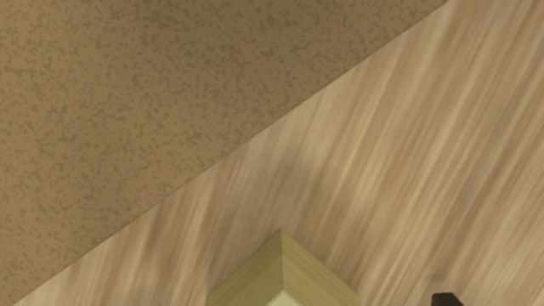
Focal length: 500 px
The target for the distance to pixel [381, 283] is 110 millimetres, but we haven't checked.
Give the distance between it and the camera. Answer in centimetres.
Looks like 18.6 centimetres.
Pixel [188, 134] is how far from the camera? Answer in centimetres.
It's roughly 12.5 centimetres from the lens.
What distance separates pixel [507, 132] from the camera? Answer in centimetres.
16.8 centimetres from the camera.
